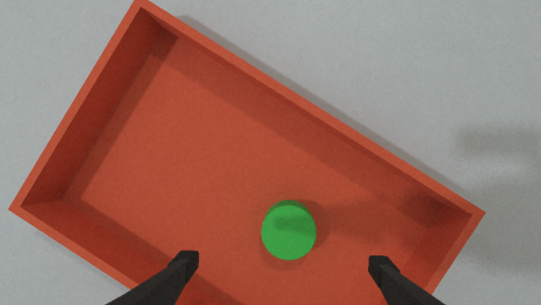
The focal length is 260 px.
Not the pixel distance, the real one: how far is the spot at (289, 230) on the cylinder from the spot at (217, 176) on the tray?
approximately 0.08 m
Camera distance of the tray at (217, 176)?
approximately 0.23 m
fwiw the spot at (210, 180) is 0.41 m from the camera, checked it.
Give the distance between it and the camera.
0.41 m
